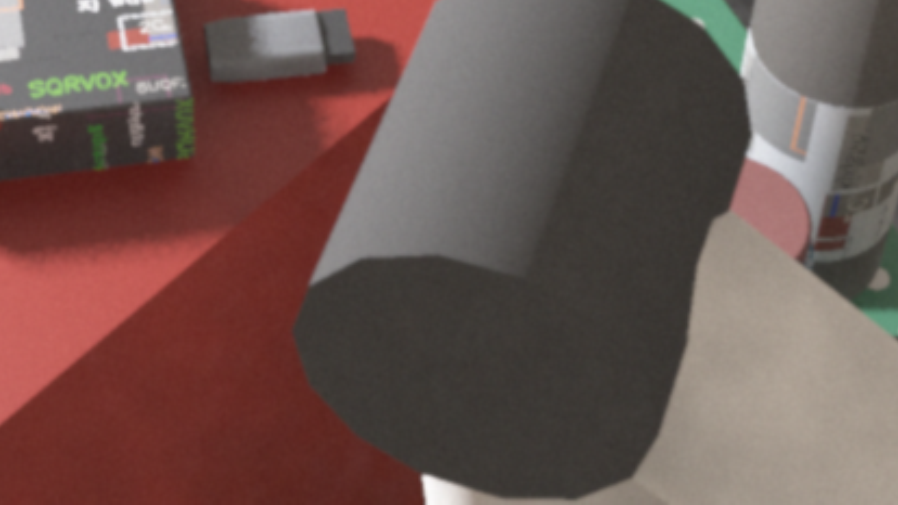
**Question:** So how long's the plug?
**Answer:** About 4 cm.

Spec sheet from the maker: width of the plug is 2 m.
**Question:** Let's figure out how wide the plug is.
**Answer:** I think there's been a mix-up: it looks like 2 cm, not 2 m.

